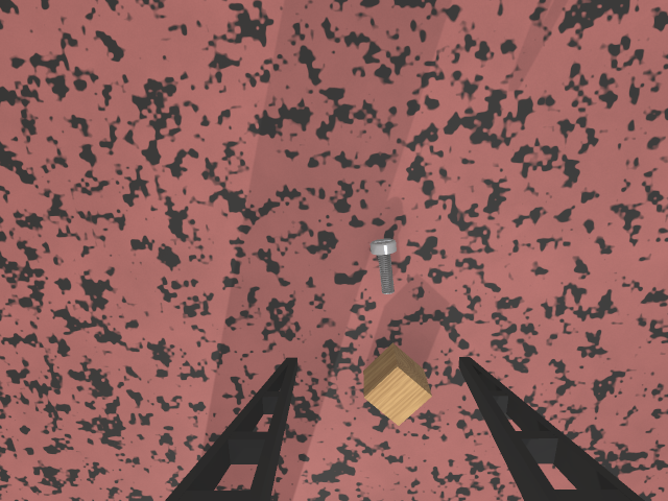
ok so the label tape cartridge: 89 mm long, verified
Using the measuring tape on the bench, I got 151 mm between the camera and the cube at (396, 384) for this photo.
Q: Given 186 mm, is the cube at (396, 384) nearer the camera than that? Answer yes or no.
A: yes
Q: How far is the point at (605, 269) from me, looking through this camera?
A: 154 mm
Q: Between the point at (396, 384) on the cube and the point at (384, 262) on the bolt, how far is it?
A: 52 mm
